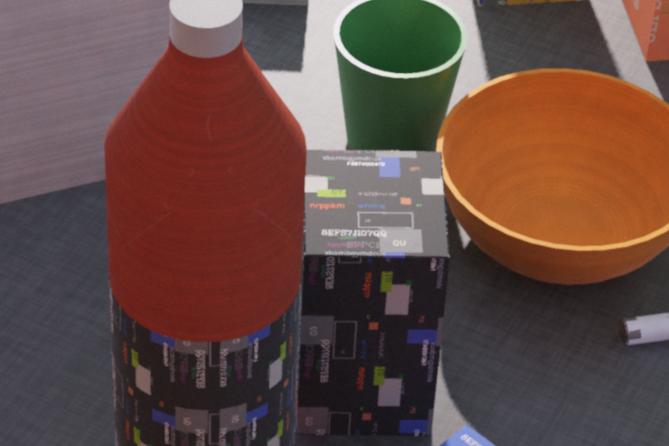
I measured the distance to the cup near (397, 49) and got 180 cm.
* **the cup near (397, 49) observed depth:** 180 cm.
